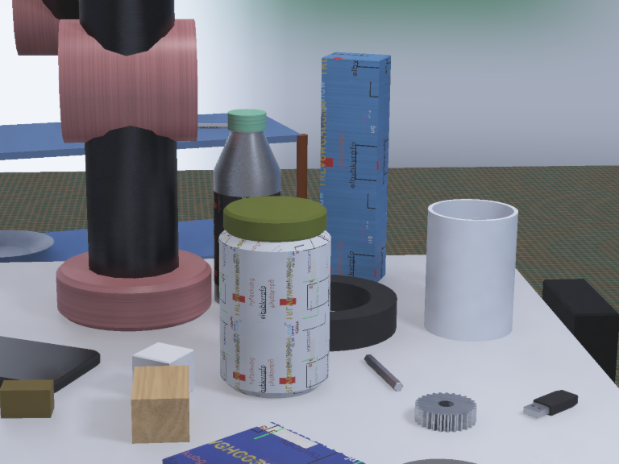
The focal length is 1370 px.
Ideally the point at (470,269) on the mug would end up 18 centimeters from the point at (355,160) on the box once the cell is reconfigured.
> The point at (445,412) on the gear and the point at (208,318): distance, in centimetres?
26.7 centimeters
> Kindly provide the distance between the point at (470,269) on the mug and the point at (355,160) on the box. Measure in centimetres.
16.8 centimeters
